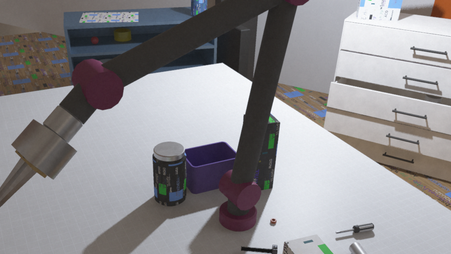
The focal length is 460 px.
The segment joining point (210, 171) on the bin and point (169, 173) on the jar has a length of 132 mm.
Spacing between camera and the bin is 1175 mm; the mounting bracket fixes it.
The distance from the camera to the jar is 1087 mm.
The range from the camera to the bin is 1175 mm.
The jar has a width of 79 mm.
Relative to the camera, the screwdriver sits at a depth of 1059 mm.
